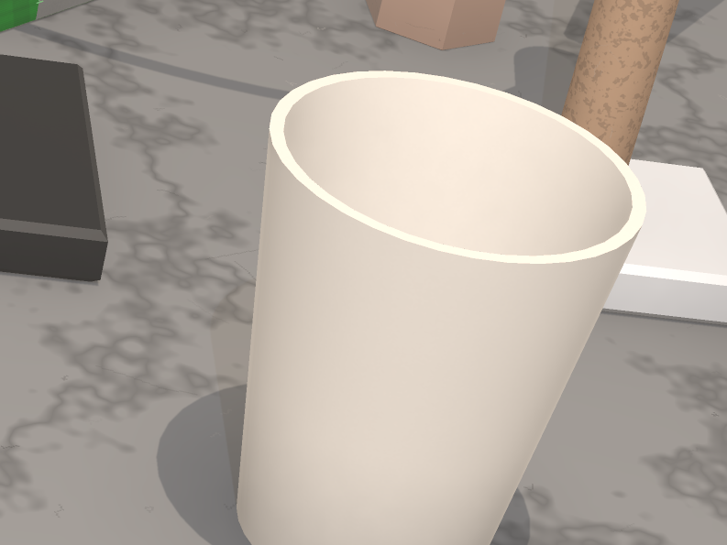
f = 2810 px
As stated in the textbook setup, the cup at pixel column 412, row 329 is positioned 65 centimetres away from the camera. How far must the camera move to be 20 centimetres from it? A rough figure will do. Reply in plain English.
That would be 45 centimetres.
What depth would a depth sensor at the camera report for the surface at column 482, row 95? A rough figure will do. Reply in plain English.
71 centimetres.
